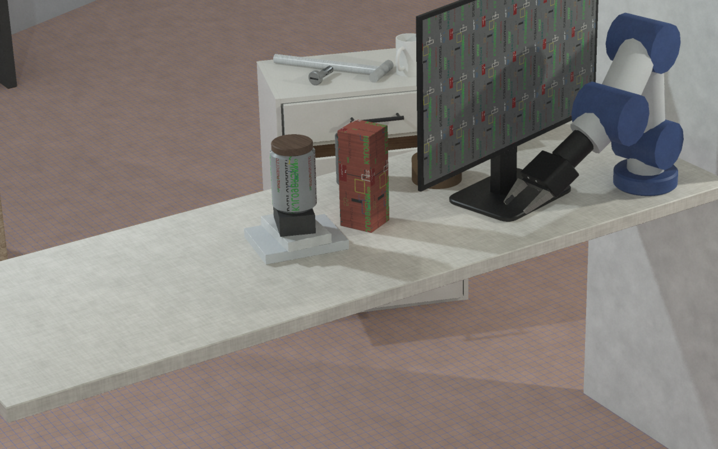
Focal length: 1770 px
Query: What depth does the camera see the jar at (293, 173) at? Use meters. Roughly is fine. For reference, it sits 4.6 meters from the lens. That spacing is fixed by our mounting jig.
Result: 4.6 meters
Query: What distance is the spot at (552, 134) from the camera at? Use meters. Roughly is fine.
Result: Around 5.4 meters
